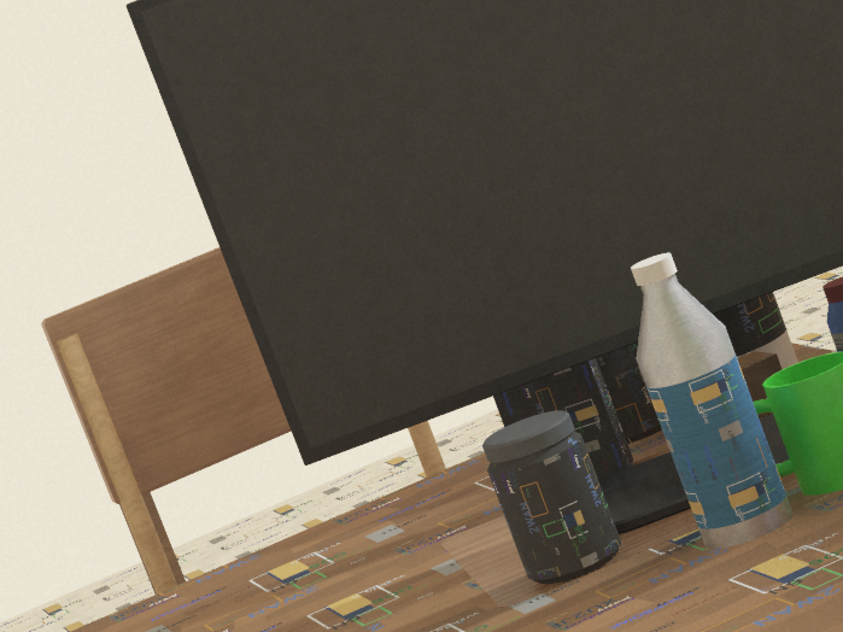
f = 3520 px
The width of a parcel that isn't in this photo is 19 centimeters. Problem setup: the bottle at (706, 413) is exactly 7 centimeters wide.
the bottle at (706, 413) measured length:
22 centimeters
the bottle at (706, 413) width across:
7 centimeters
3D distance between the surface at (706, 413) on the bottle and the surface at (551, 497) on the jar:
15 centimeters
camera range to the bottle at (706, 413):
260 centimeters
